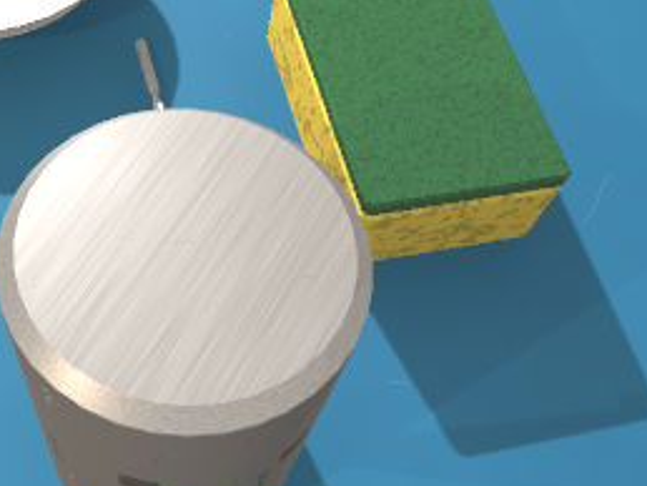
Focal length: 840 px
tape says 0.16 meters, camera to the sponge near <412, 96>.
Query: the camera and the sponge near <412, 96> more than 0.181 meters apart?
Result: Nope.
